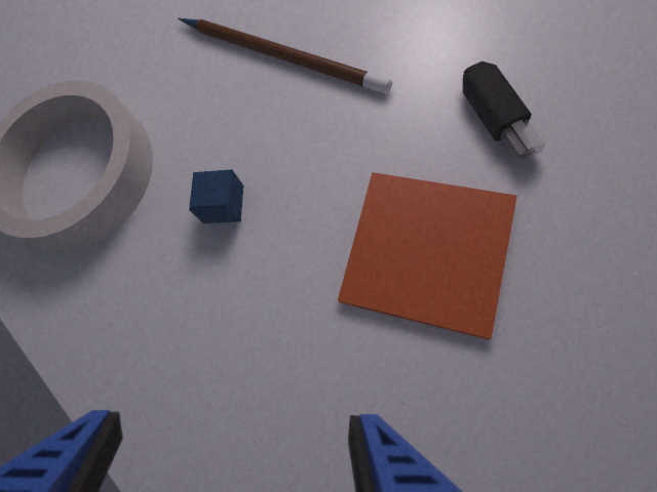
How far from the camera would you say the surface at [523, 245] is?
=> 21.2 cm
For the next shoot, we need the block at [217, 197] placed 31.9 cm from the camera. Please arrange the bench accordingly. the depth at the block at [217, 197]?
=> 21.9 cm
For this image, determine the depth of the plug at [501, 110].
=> 21.8 cm
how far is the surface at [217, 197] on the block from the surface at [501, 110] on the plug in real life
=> 13.6 cm
